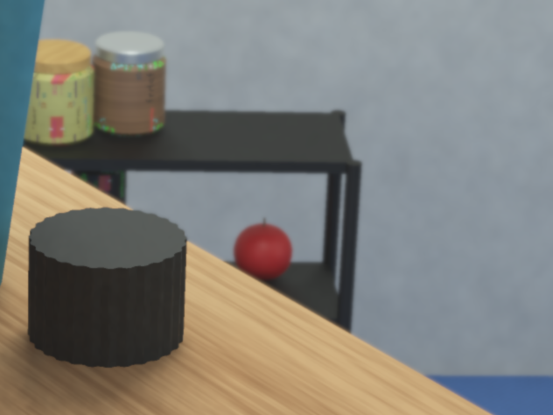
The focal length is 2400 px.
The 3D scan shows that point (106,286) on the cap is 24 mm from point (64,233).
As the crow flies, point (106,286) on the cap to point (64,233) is 24 mm.
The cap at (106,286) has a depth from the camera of 575 mm.
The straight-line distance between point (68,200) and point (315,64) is 3089 mm.
